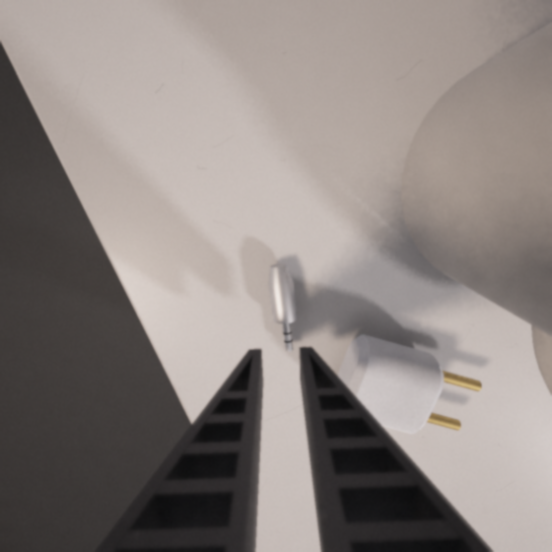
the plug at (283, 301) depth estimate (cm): 12.6
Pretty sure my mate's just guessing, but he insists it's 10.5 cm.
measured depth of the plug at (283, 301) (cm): 12.6
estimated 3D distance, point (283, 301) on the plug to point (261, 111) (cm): 6.8
